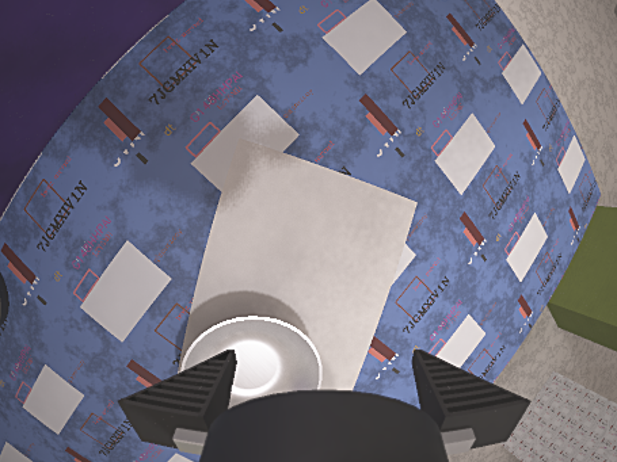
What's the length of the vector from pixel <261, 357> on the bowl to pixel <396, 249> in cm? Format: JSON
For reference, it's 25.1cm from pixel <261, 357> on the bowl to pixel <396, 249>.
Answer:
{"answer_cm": 25.1}
